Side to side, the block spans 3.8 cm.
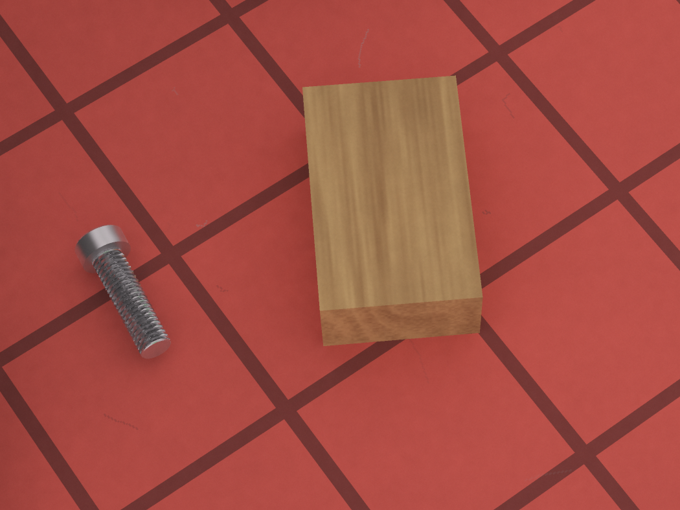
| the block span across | 3.8 cm |
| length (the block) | 6.5 cm |
